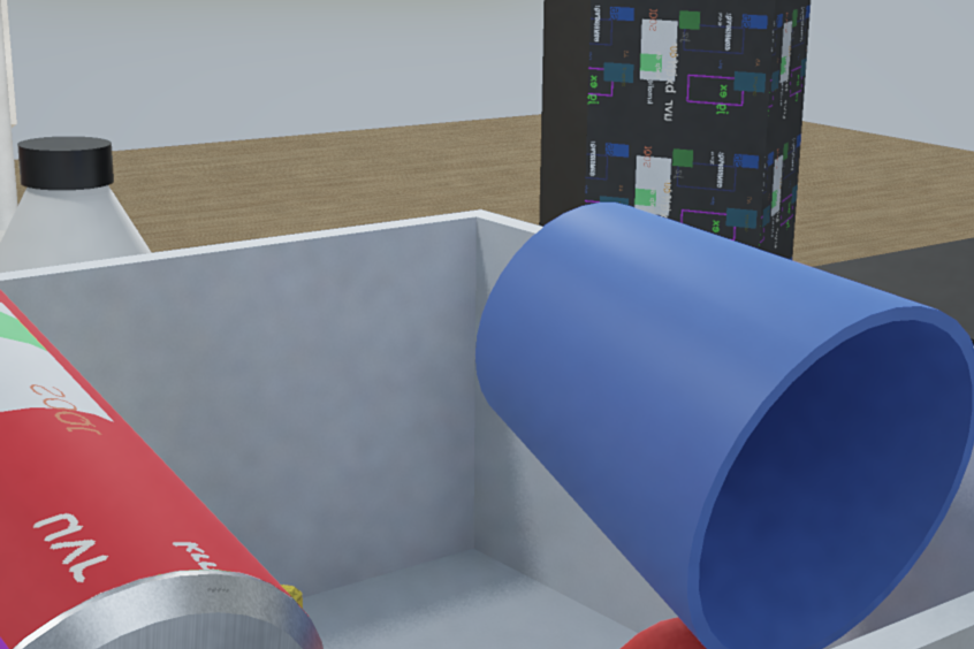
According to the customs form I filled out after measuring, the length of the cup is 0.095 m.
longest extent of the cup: 0.095 m
